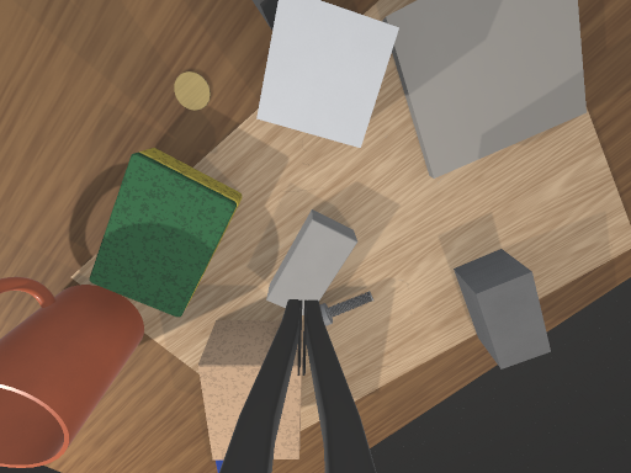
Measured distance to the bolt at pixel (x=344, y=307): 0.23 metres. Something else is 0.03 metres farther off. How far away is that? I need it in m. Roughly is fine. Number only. 0.26
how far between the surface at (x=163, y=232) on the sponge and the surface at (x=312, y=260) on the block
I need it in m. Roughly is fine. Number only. 0.09
